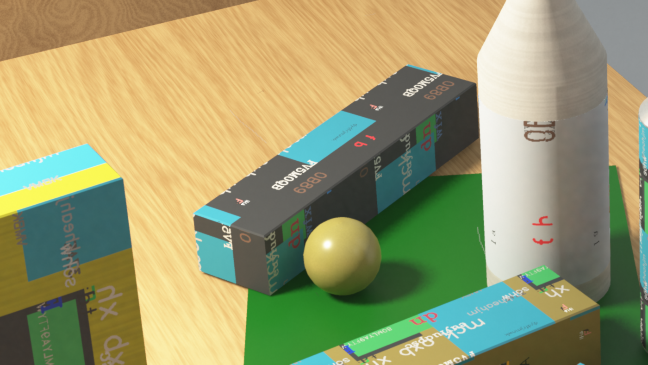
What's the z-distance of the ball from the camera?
1.25 meters

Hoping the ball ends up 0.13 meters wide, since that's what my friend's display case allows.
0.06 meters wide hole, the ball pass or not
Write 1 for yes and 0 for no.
1

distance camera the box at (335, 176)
1.31 meters

